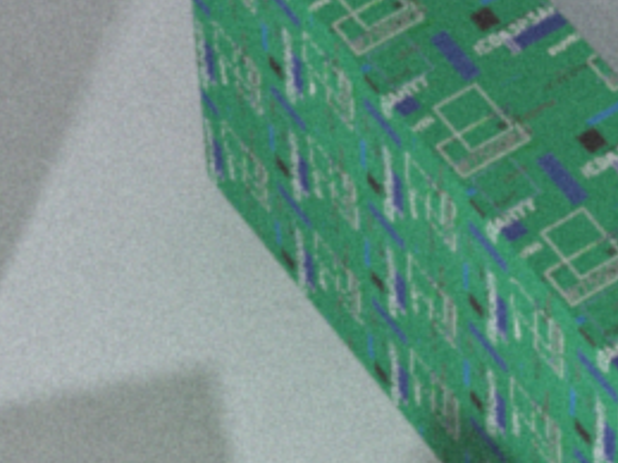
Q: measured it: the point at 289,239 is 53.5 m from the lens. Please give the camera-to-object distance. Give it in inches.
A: 53.5 m can't be right. It looks like about 53.5 inches.
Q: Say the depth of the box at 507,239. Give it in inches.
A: Around 46.9 inches
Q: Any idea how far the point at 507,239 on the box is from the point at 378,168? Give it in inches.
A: Around 2.9 inches
